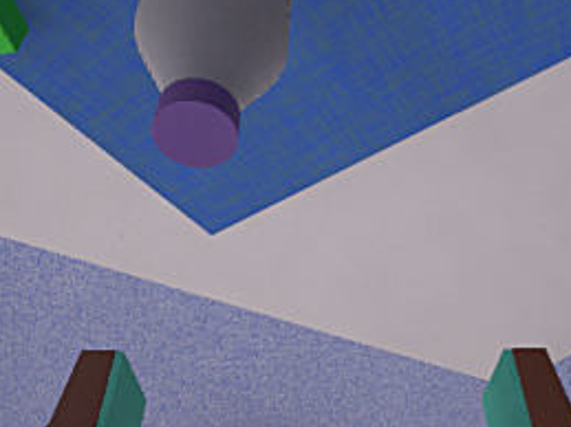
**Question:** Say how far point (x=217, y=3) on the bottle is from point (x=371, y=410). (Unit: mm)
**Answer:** 2808 millimetres.

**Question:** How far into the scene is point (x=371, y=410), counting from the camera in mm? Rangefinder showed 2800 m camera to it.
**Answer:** I think there's been a mix-up: it looks like 2787 millimetres, not 2800 m.

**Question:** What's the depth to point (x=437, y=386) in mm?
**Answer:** 2586 millimetres.

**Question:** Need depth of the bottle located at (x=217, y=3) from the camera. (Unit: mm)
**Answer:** 222 millimetres.

